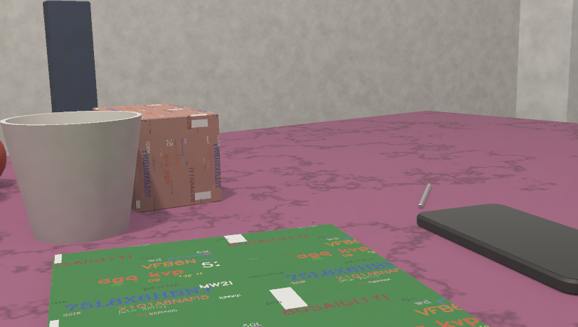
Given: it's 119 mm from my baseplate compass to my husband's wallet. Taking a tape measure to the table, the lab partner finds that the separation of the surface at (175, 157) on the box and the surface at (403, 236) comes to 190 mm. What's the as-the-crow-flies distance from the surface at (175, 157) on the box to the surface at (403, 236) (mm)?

190 mm

